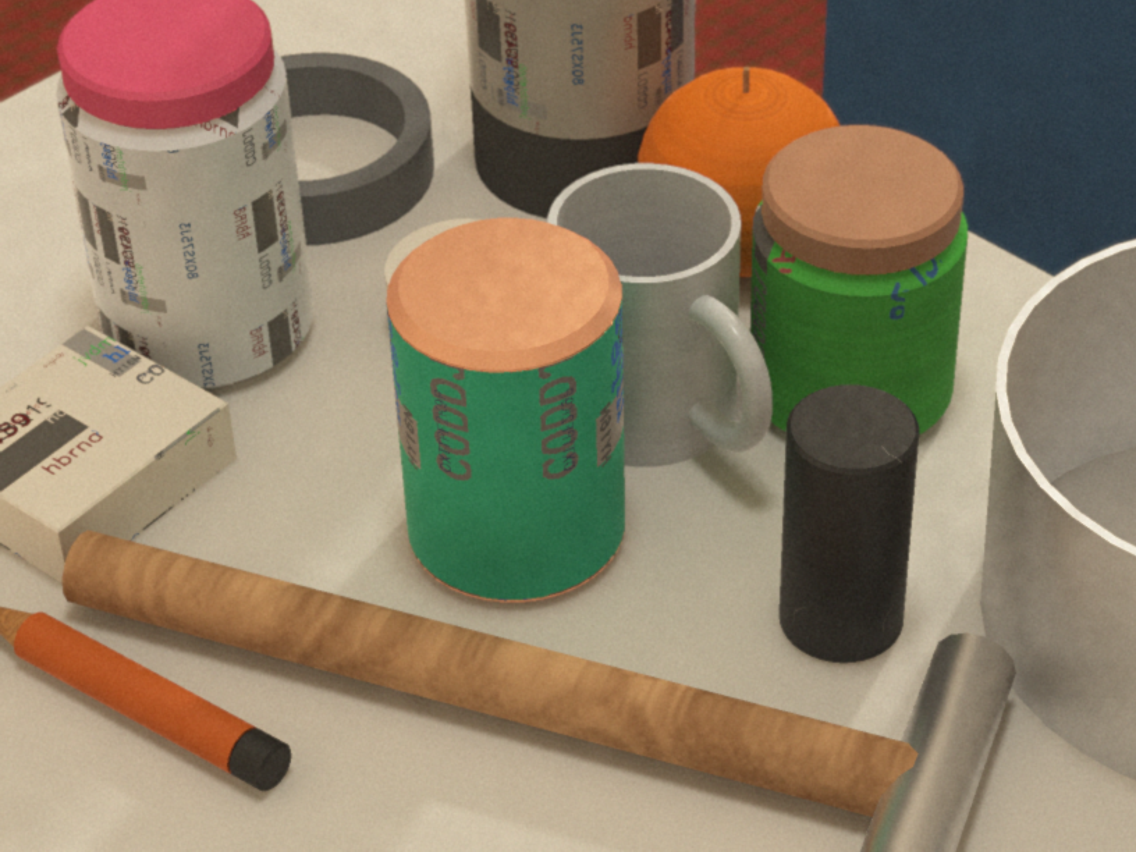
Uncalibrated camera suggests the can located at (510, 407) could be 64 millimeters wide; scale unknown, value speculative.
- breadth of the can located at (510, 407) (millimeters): 72
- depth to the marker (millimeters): 834
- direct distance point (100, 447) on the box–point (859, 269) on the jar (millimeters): 263
